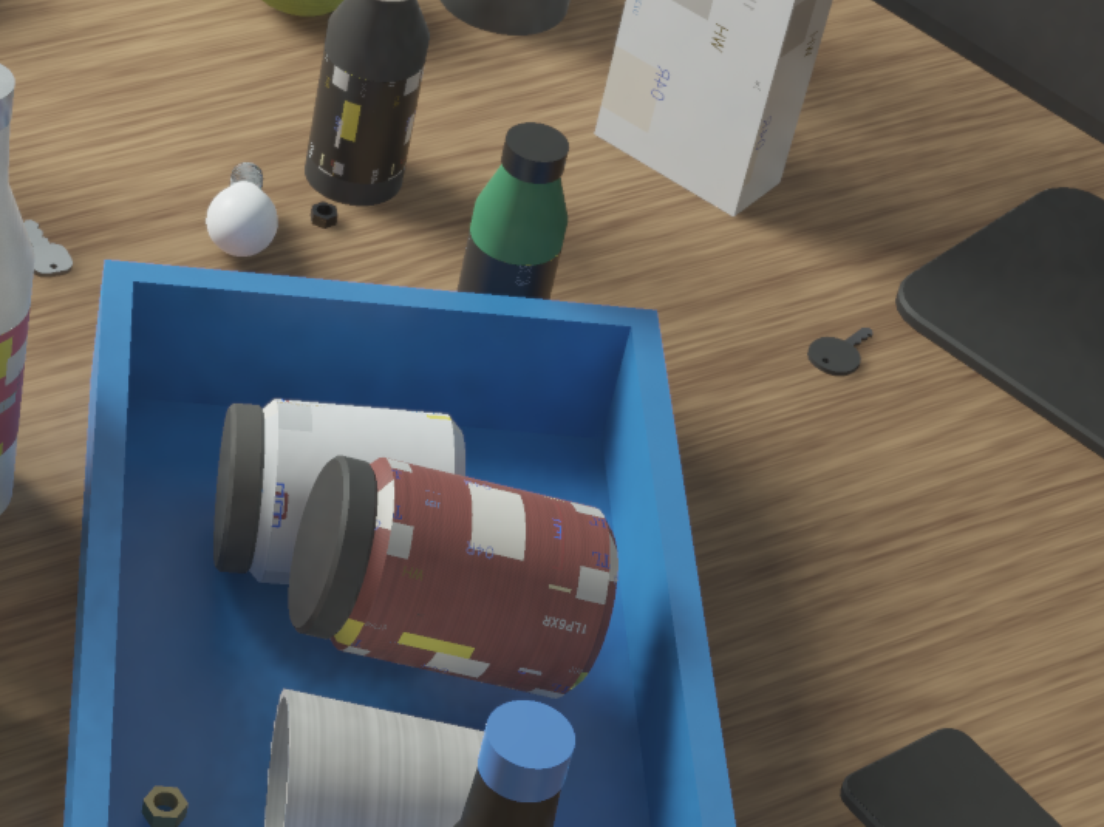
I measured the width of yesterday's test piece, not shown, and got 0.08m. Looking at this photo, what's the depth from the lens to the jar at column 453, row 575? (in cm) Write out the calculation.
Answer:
Actual size ≈ 8.0 cm
Edges: (433, 669), (475, 479)
Size in the image = √((475 − 433)² + (669 − 479)²) = 195 px
Focal length ≈ 3100 px
Distance = focal length × actual size / size in the image = 3100 × 8.0 / 195 = 127.2 cm
